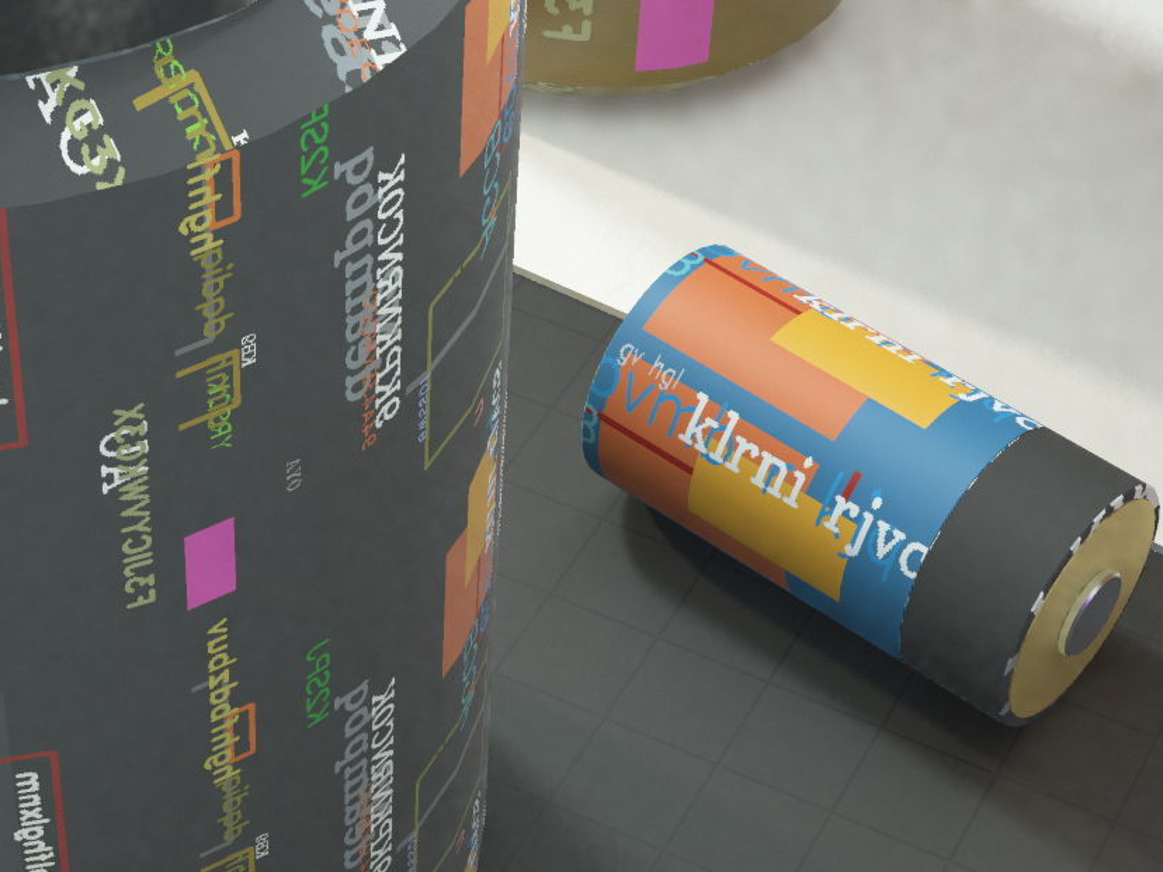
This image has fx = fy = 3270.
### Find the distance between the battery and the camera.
30.1 centimetres from the camera.

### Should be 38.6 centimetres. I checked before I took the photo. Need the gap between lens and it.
38.6 centimetres from the camera.

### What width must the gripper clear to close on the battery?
3.3 centimetres

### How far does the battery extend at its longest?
7 centimetres.

